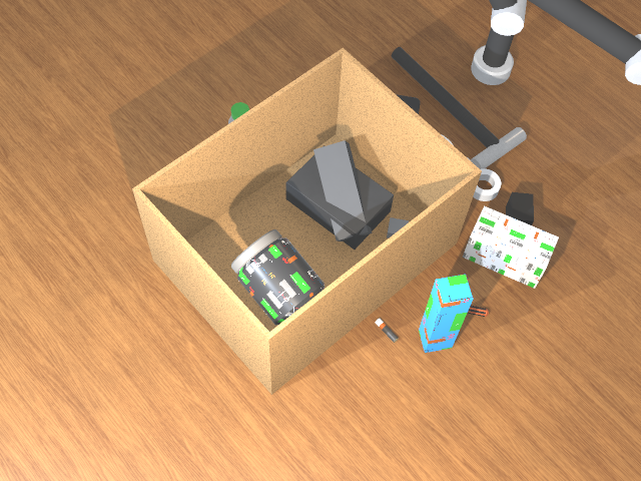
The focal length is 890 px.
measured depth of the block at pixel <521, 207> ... 1454 mm.
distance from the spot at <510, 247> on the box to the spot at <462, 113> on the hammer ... 302 mm.
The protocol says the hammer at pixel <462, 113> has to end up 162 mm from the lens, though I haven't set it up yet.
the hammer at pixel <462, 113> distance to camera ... 1570 mm.
